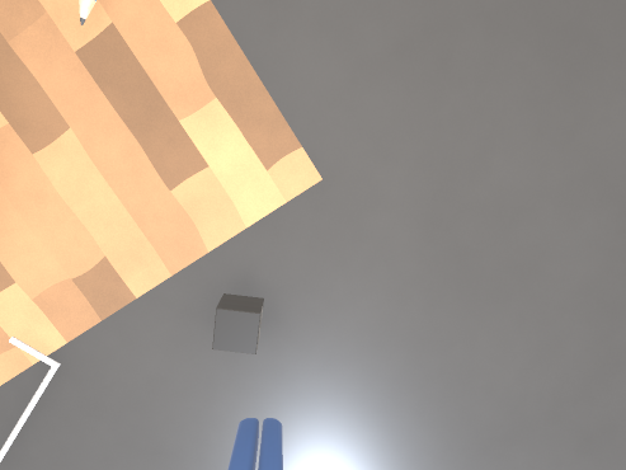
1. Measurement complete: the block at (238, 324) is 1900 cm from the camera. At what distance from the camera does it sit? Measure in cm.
About 18.1 cm, going by the photo. Is 1900 cm a typo?
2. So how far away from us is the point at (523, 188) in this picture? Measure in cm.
Around 19.6 cm
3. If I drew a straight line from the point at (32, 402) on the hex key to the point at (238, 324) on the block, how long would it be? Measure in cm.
Around 12.1 cm
